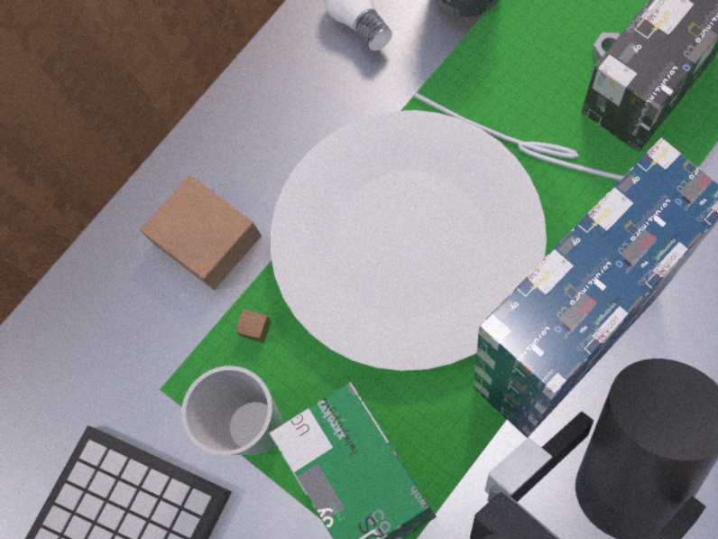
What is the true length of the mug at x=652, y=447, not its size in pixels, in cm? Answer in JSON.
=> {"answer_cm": 13.8}
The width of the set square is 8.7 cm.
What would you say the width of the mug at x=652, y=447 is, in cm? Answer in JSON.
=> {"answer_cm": 8.1}
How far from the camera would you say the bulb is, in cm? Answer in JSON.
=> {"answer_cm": 74.5}
